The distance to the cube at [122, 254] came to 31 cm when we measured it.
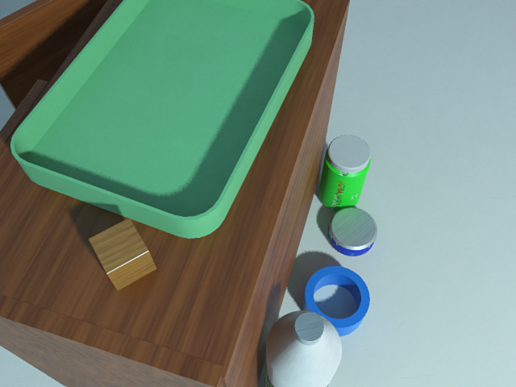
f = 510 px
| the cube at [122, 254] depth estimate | 31 cm |
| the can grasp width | 6 cm |
